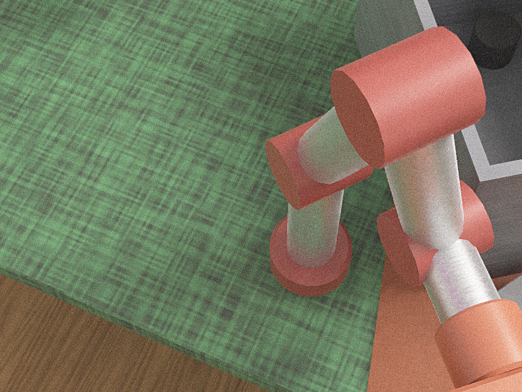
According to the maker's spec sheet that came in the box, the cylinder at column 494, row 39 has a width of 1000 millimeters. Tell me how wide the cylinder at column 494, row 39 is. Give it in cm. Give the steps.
1000 millimeters can't be right, so I'll go by the picture.
Depth ≈ 97.0 cm
Edge pixels: (472, 32), (515, 47)
Apparent size = √((515 - 472)² + (47 - 32)²) = 46 px
Focal length ≈ 940 px
Physical size = depth × apparent size / focal length = 97.0 × 46 / 940 = 4.7 cm
